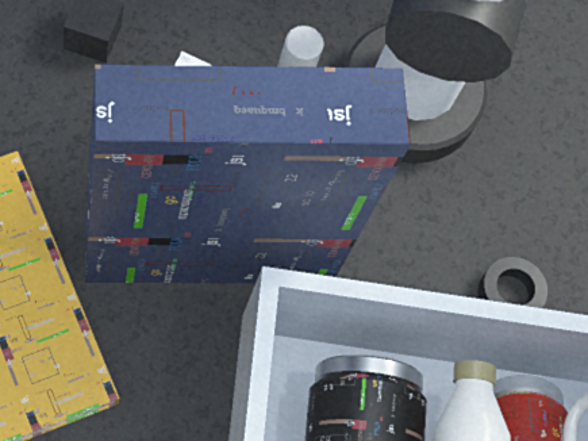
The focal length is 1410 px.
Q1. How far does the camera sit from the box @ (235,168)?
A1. 94.8 cm

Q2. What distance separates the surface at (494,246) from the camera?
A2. 122 cm

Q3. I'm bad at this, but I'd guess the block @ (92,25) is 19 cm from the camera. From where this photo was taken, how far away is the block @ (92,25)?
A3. 119.3 cm

